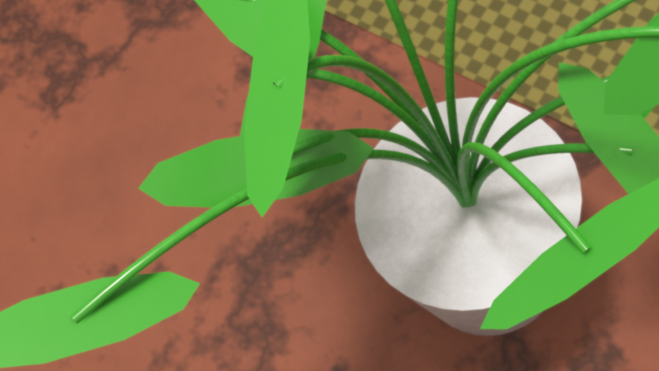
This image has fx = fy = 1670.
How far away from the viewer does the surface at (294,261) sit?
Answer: 0.877 m
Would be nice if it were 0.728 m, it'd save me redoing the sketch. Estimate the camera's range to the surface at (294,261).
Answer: 0.877 m
